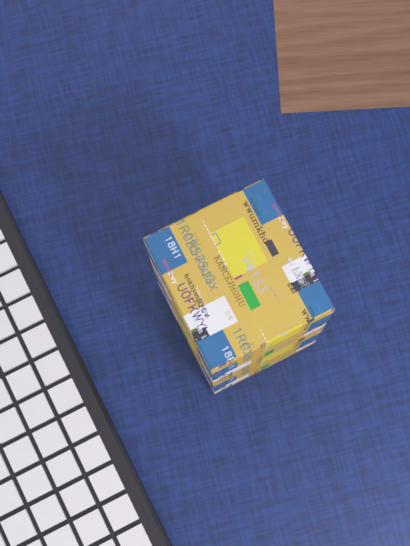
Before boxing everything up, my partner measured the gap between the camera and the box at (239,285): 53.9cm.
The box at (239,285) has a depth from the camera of 53.9cm.
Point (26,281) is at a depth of 66.6cm.
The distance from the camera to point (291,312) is 53.5cm.
